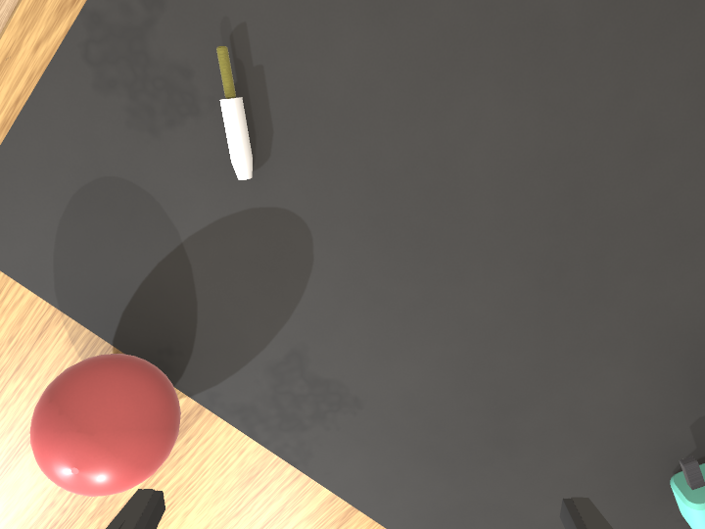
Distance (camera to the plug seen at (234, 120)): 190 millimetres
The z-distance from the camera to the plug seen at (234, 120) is 190 millimetres.
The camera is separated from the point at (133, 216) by 211 millimetres.
